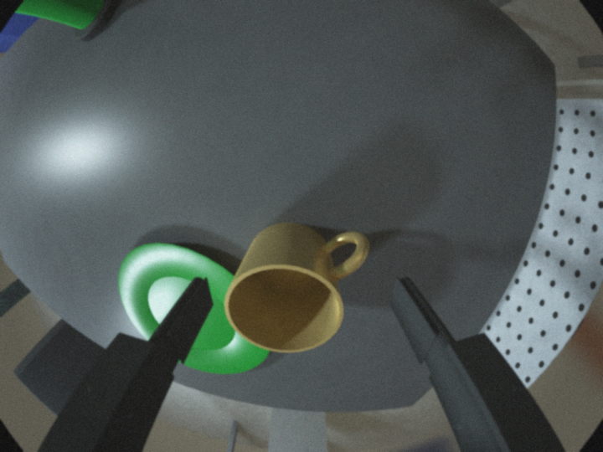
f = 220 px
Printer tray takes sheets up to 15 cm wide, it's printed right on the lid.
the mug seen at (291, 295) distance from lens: 24 cm.
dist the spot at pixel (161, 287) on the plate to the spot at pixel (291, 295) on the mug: 17 cm.
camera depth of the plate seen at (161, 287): 25 cm.
